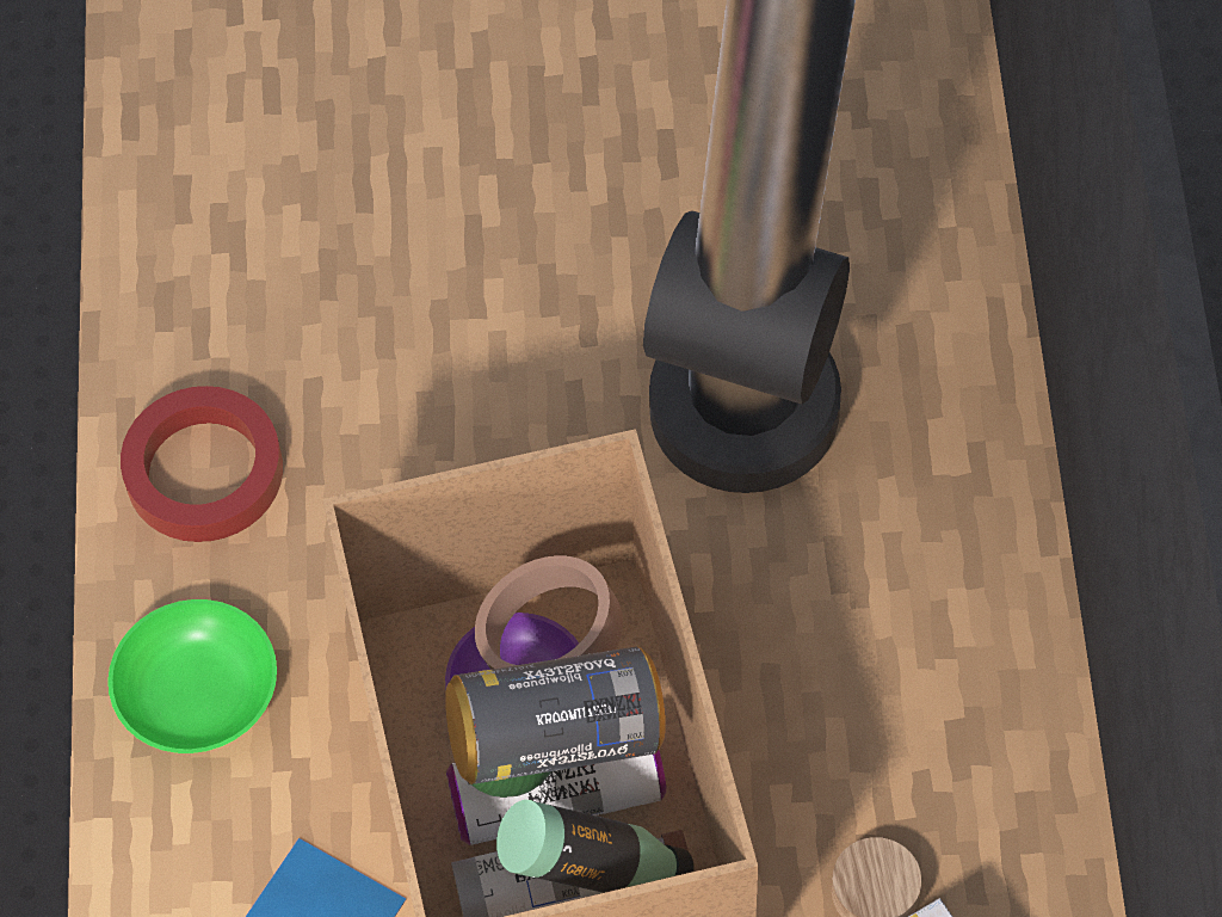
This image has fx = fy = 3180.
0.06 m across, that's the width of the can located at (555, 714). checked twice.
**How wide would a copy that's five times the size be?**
0.3 m.

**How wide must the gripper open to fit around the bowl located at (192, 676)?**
0.1 m.

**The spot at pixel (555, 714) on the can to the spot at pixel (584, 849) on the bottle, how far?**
0.08 m.

